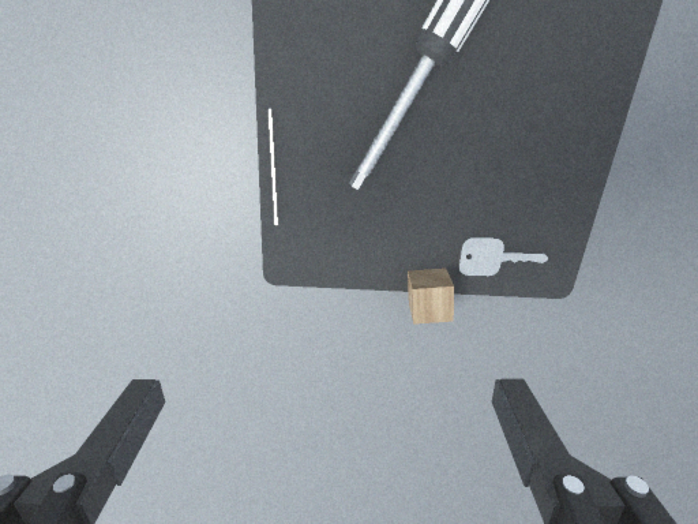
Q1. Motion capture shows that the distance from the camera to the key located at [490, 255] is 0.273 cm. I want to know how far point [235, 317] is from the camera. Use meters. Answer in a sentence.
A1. The depth is 0.301 m.

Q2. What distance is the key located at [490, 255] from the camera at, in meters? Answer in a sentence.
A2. 0.273 cm can't be right. It looks like about 0.273 m.

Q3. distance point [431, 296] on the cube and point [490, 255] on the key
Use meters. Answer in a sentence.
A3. They're about 0.049 m apart.

